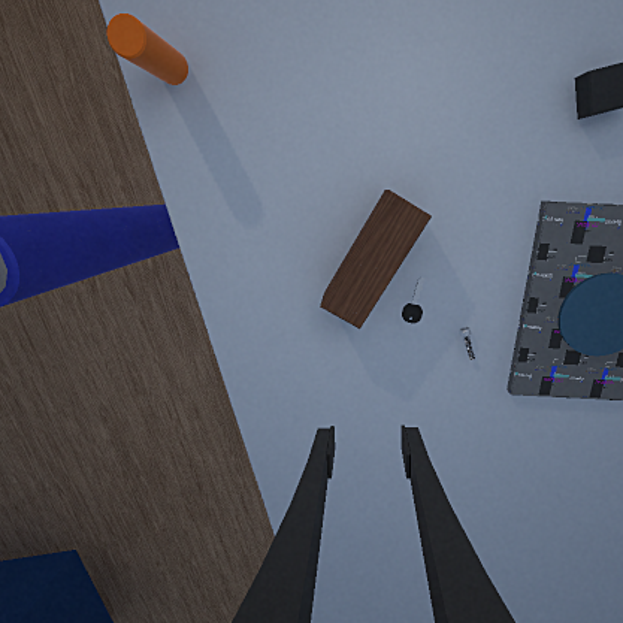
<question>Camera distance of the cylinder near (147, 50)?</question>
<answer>The depth is 0.266m.</answer>
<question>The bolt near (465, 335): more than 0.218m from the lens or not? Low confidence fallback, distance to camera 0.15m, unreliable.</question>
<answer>yep</answer>
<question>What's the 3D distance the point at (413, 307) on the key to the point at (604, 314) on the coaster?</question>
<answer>Somewhere around 0.186m.</answer>
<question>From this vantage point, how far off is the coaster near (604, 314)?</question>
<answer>Maybe 0.334m.</answer>
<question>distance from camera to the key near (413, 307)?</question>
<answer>That's 0.366m.</answer>
